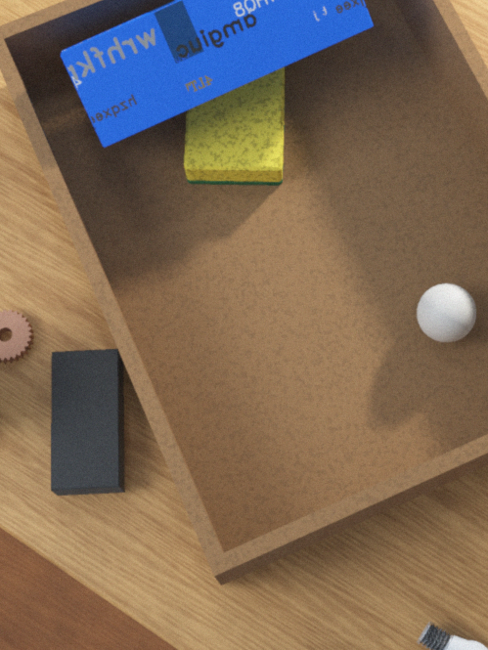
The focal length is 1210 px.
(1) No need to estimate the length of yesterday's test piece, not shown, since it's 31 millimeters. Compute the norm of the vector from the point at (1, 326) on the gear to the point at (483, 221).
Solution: They're about 346 millimeters apart.
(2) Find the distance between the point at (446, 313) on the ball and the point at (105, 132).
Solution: Estimated: 254 millimeters.
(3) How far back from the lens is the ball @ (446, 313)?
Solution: It's 798 millimeters away.
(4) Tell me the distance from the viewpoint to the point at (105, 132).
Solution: I'd estimate 796 millimeters.
